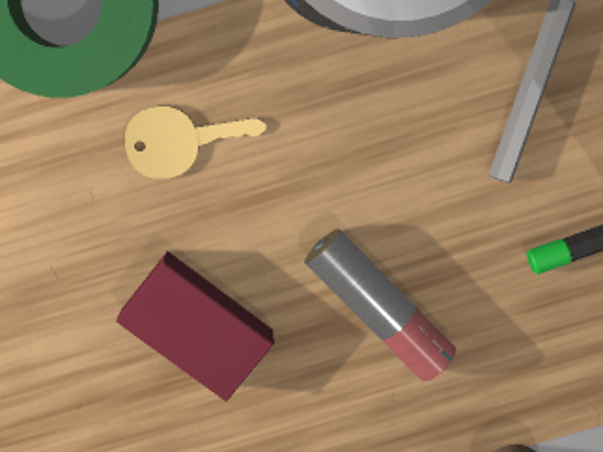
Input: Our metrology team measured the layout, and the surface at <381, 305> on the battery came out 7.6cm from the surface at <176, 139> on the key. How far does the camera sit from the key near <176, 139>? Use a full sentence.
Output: The key near <176, 139> is at a depth of 26.8cm.
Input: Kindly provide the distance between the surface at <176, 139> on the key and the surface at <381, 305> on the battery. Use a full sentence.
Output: The distance from the surface at <176, 139> on the key to the surface at <381, 305> on the battery is 7.6cm.
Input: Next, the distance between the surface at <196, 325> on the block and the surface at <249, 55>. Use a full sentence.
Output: Between the surface at <196, 325> on the block and the surface at <249, 55>, the distance is 7.9cm.
